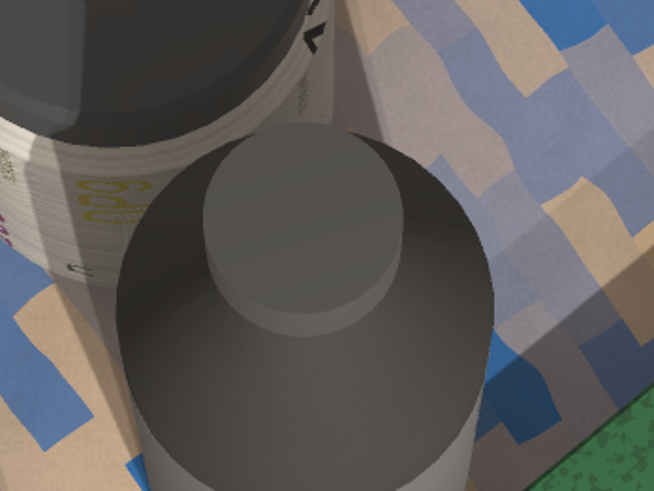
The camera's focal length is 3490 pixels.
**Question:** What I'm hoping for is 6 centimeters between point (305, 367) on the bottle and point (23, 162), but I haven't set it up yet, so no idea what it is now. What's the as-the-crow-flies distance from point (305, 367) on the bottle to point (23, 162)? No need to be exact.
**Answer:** 10 centimeters

